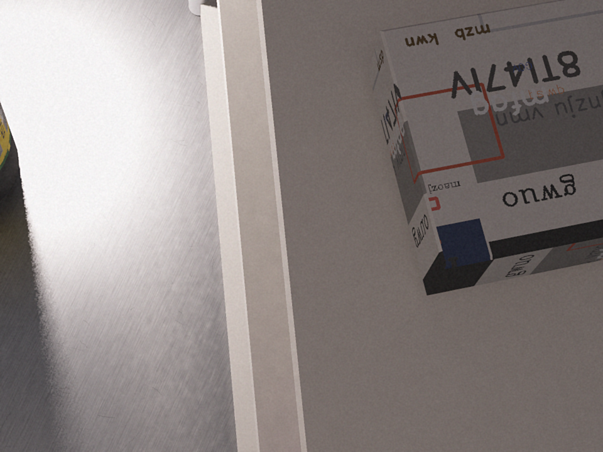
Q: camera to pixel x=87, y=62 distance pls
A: about 893 millimeters
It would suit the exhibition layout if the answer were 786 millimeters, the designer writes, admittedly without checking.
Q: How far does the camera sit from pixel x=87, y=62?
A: about 893 millimeters
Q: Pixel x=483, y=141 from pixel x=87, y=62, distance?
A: about 582 millimeters
